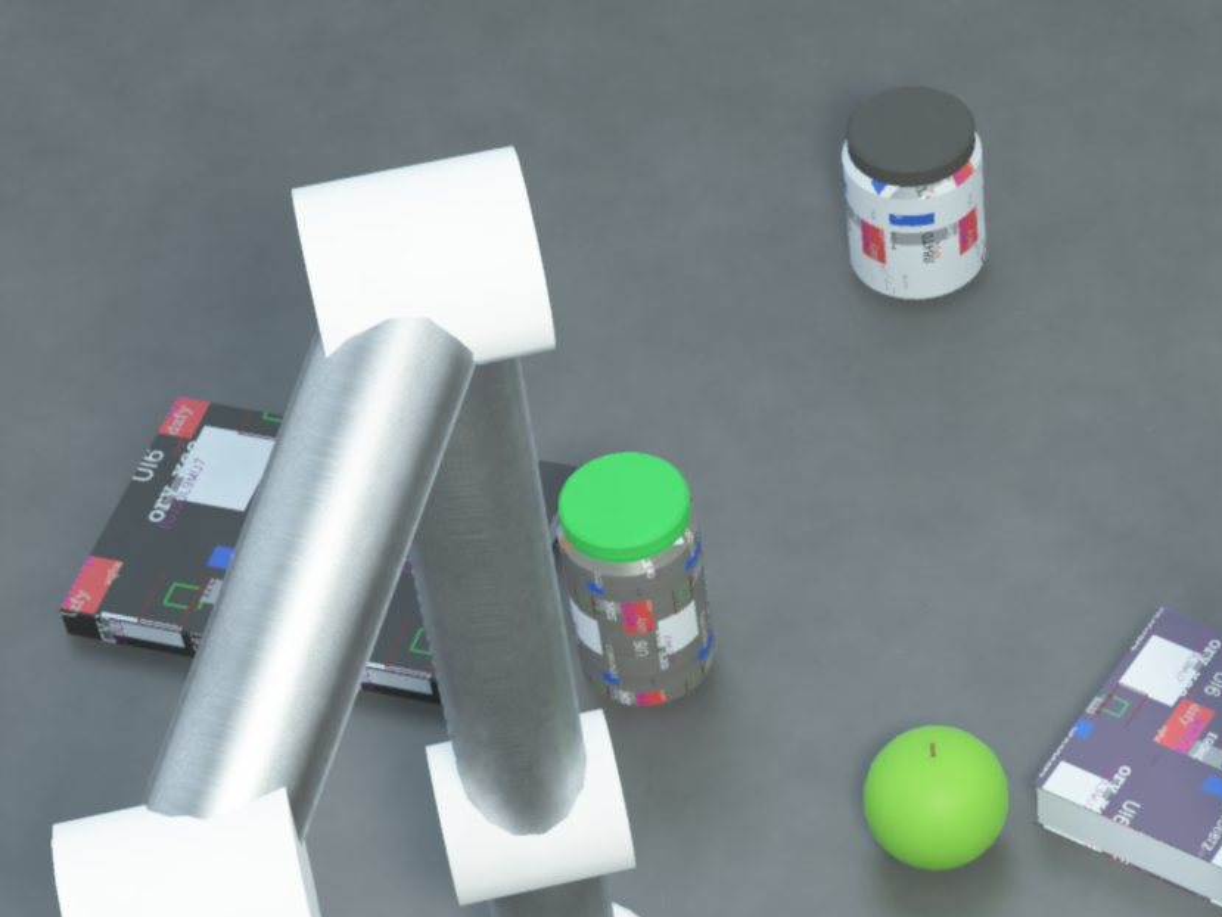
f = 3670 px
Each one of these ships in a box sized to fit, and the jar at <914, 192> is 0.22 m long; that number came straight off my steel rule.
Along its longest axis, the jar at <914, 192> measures 0.22 m.
